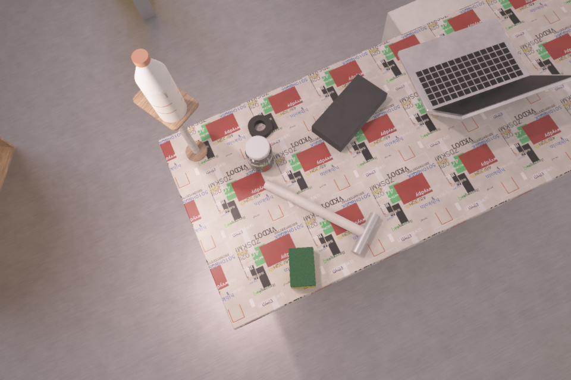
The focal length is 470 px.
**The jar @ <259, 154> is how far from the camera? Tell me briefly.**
The jar @ <259, 154> sits about 45.6 in away.

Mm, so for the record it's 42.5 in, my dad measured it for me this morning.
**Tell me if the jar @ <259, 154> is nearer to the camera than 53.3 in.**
Yes

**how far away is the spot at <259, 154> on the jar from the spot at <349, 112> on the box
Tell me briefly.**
It comes to 10.1 in.

